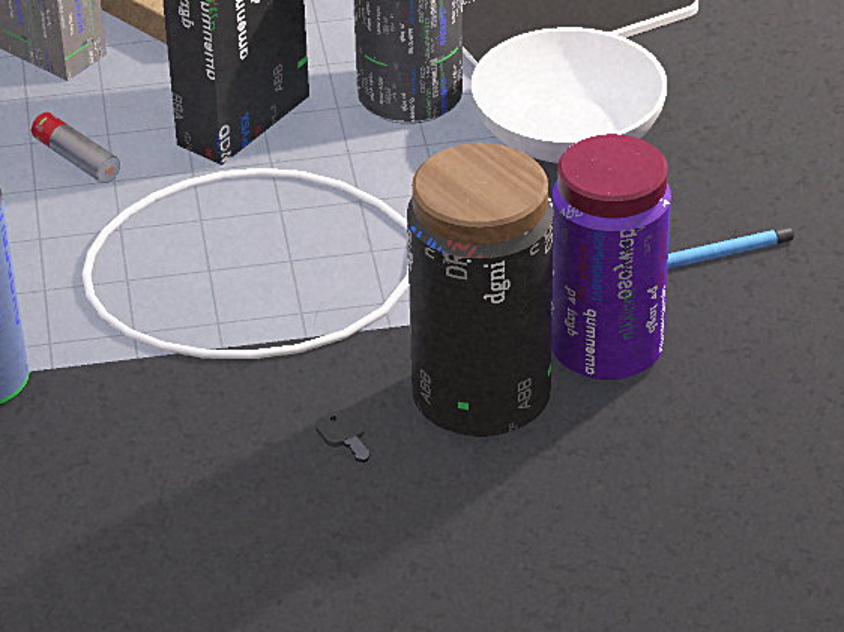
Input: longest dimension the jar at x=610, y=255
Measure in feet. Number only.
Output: 0.4
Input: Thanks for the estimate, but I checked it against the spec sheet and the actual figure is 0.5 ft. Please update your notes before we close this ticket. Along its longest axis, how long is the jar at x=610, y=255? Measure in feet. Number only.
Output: 0.5
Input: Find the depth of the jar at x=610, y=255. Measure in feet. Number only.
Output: 5.4
